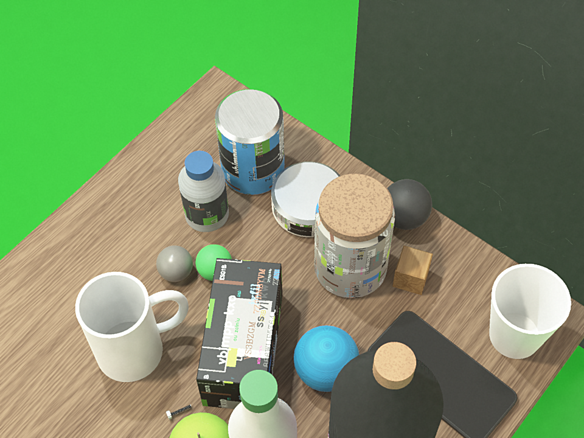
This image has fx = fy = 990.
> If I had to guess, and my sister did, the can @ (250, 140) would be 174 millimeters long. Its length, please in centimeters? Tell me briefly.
Probably 12.5 cm.
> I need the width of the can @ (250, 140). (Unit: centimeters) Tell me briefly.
Close to 7.2 cm.
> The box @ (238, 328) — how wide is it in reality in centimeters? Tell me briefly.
7.4 cm or so.
